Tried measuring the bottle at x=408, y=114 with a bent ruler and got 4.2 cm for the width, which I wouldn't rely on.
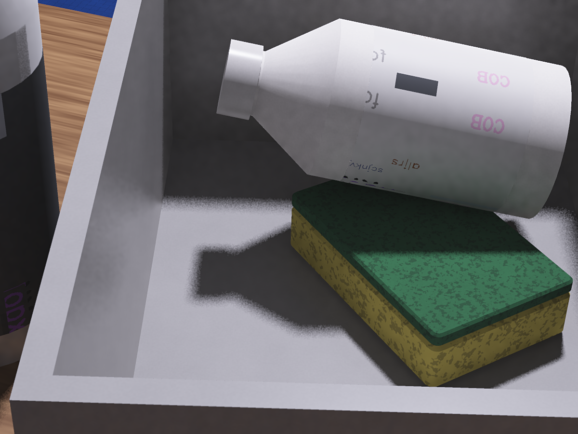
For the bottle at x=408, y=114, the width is 6.2 cm.
